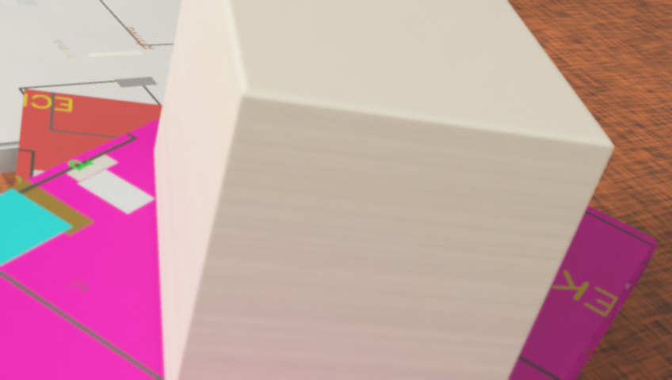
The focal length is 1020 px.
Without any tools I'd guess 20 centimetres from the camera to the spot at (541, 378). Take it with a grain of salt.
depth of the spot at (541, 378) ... 22 centimetres
